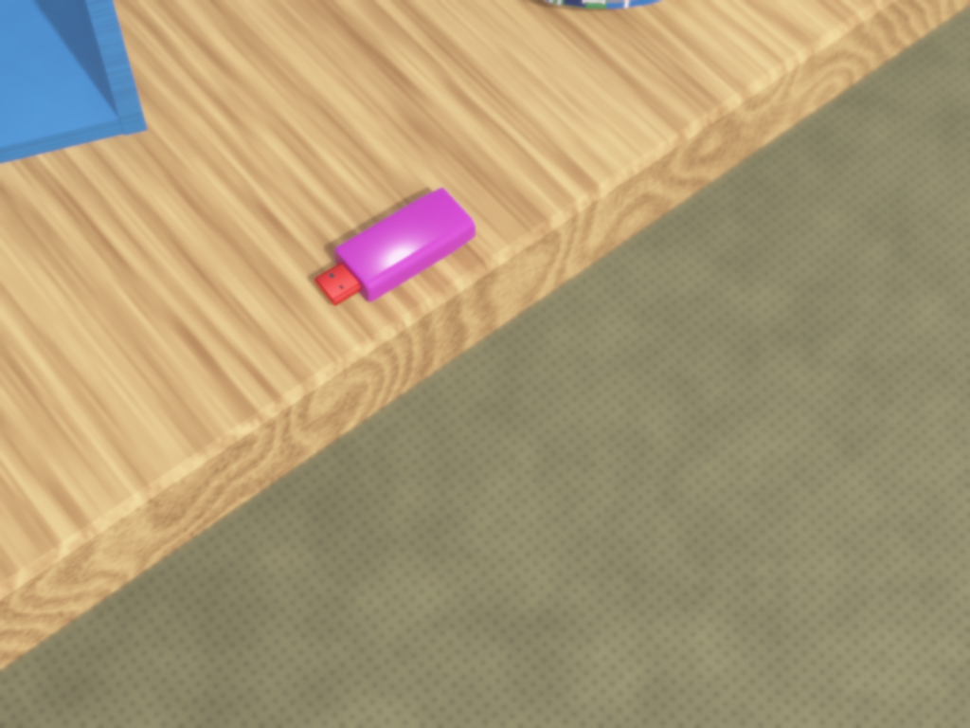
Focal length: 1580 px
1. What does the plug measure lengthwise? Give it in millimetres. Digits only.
36
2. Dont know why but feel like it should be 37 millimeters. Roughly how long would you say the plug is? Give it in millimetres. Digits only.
36
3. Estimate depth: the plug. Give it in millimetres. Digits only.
339
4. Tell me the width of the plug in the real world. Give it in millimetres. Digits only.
14
